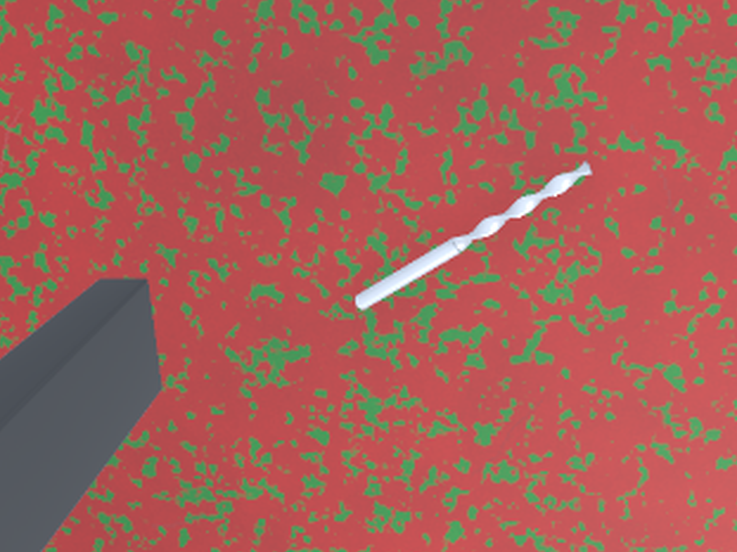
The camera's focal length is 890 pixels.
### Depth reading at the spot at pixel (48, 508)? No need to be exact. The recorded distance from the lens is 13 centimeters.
13 centimeters

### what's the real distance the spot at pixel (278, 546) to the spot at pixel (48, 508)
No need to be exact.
10 centimeters

